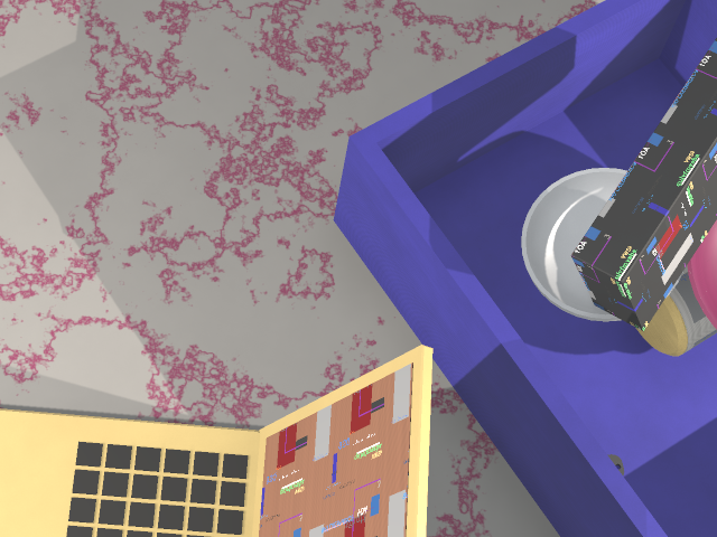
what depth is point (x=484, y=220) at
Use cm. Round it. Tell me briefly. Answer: Approximately 128 centimetres.
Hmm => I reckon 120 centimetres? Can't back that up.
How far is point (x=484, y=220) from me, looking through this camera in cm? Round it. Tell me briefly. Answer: It's 128 centimetres away.
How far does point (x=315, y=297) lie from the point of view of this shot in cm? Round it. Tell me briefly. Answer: That's 124 centimetres.
